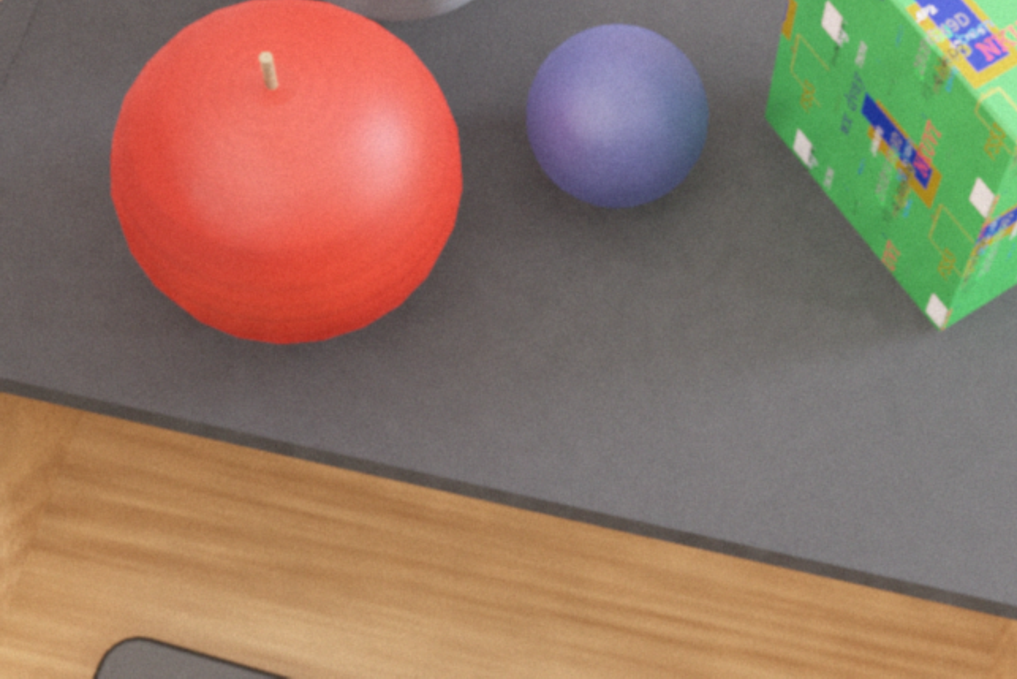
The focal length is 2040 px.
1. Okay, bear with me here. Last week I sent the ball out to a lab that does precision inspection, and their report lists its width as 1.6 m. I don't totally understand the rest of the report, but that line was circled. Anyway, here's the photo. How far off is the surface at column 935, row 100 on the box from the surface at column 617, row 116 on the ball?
about 2.9 inches
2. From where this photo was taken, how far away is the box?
about 16.7 inches
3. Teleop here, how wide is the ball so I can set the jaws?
About 1.6 inches, going by the photo. Is 1.6 m a typo?
